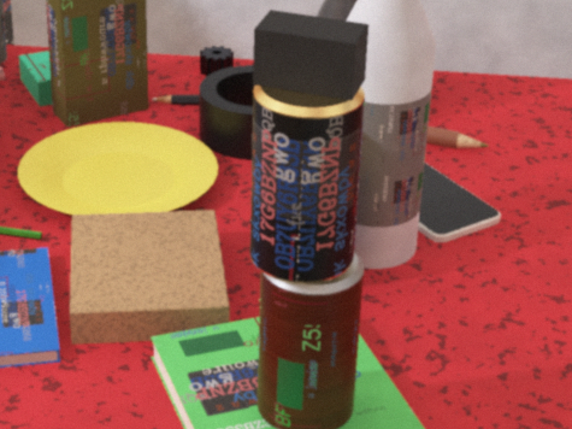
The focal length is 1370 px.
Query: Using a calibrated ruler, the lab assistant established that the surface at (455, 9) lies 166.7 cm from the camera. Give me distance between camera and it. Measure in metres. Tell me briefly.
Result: Based on your figure, 1.667 meters.
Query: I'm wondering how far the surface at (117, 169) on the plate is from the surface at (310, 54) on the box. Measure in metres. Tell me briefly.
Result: Straight line: 0.479 meters.
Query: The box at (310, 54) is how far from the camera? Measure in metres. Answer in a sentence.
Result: The camera is 0.766 meters from the box at (310, 54).
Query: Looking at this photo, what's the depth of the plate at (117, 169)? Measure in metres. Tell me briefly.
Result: Depth: 1.213 meters.
